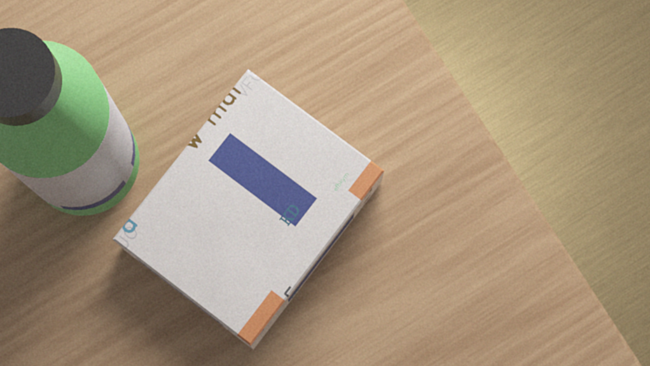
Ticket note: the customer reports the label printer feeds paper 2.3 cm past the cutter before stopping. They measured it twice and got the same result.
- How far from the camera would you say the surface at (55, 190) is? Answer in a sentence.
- That's 51.9 cm.
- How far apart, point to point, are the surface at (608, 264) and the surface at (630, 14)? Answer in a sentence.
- I get 26.4 cm.
